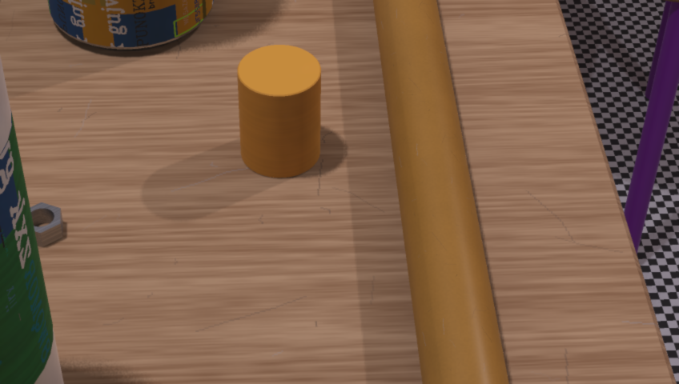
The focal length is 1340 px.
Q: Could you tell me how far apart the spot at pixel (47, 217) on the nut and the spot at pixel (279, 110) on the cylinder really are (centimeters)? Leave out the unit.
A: 8.6
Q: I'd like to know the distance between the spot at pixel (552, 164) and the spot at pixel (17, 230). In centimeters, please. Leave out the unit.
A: 22
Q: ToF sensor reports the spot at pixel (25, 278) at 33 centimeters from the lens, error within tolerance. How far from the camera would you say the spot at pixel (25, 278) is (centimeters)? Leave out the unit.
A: 33
